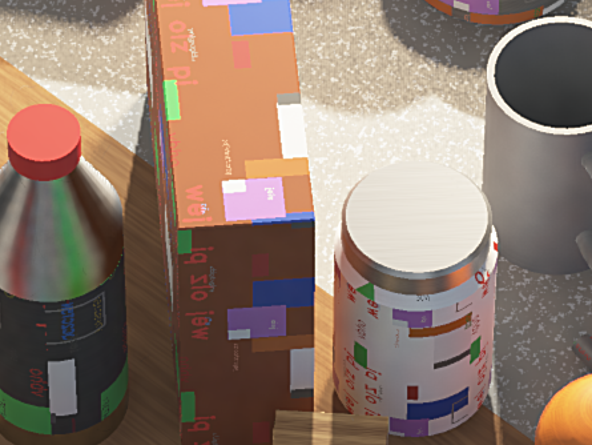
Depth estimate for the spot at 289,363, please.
Maybe 2.39 meters.
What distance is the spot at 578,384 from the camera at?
Roughly 2.39 meters from the viewpoint.
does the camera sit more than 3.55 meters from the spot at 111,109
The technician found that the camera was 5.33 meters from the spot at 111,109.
Yes.
